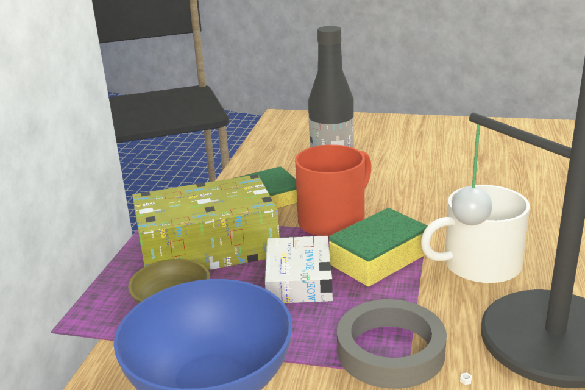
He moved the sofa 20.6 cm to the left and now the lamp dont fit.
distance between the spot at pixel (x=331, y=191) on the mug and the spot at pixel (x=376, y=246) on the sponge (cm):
10.4
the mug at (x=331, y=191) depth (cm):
84.7
